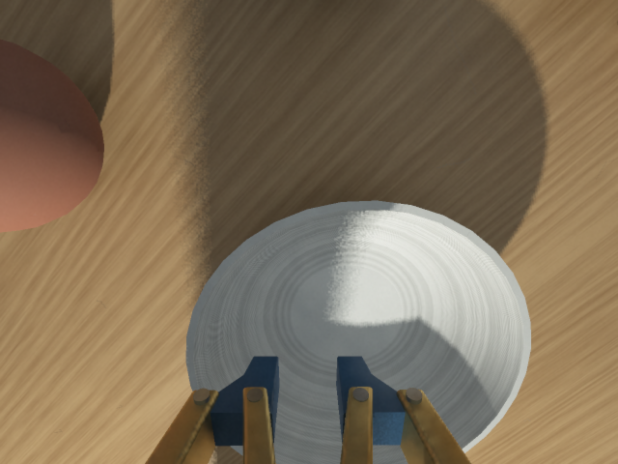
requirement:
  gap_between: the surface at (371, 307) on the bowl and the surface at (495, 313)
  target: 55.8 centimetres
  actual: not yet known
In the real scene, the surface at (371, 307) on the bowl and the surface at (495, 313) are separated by 5.7 centimetres, point to point.
